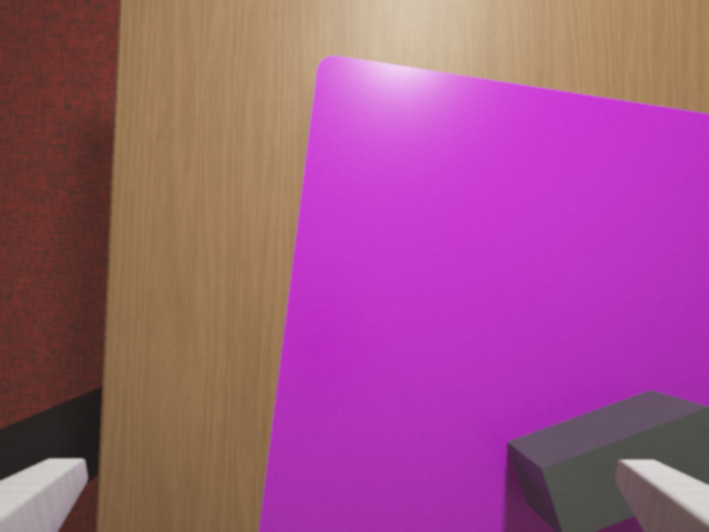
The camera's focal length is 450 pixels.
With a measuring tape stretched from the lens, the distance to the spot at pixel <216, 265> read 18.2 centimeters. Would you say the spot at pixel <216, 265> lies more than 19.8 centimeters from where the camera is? no
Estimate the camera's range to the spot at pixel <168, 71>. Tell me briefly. The depth is 18.6 centimeters.
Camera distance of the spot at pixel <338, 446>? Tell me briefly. It's 18.1 centimeters away.
